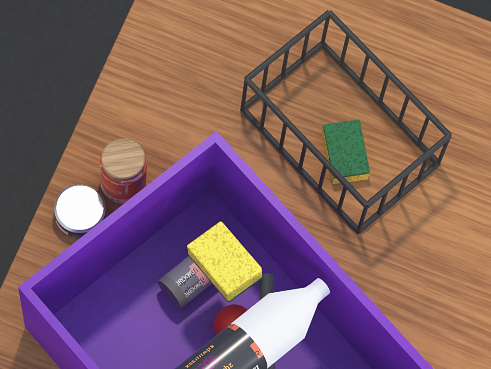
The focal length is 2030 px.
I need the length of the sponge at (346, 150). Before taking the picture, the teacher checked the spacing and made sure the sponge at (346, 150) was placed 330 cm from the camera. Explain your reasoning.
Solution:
Depth: about 330.0 cm (your figure)
Opposite edges: (339, 122), (351, 181)
Apparent size = sqrt((351 - 339)^2 + (181 - 122)^2) = 60 px
Real size = depth * apparent size / focal length = 330.0 * 60 / 2030 = 9.8 cm
